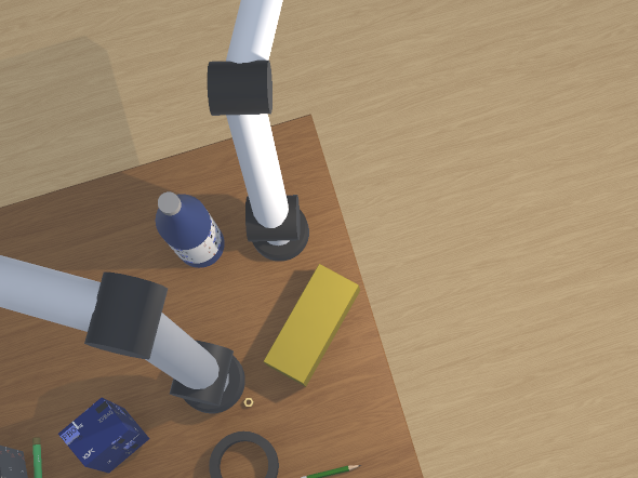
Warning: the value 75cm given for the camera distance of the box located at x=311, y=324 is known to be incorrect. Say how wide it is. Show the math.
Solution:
Depth ≈ 249.8 cm
Endpoints: (291, 313), (334, 337)
Span in the image = √((334 - 291)² + (337 - 313)²) = 49 px
Focal length ≈ 1650 px
Actual span = depth · span in the image / focal length = 249.8 · 49 / 1650 = 7.4 cm
